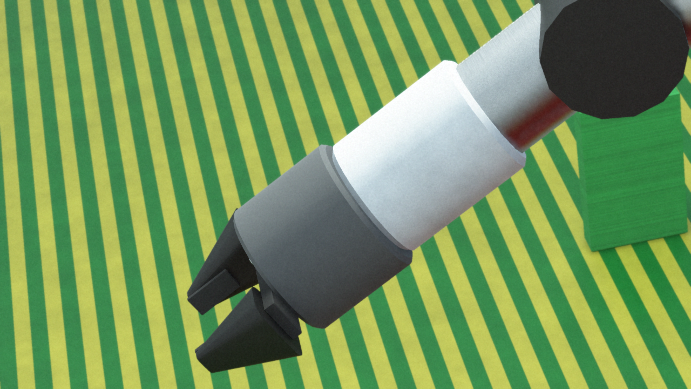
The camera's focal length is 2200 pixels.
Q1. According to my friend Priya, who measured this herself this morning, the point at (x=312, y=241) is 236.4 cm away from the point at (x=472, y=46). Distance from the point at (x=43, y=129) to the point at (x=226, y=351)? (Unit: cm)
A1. 232.7 cm

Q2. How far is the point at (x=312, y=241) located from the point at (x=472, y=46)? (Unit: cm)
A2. 236.4 cm

